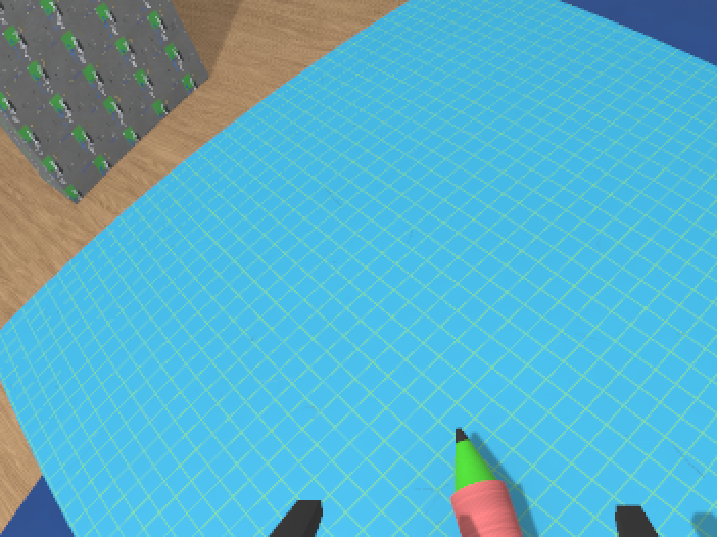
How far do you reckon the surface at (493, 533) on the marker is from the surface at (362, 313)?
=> ~11.4 cm.
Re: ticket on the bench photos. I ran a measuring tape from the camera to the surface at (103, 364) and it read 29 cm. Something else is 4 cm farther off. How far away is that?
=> 33 cm.
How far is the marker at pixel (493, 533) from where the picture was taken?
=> ~18 cm.
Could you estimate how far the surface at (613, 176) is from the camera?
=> ~26.6 cm.
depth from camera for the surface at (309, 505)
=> ~13.8 cm.
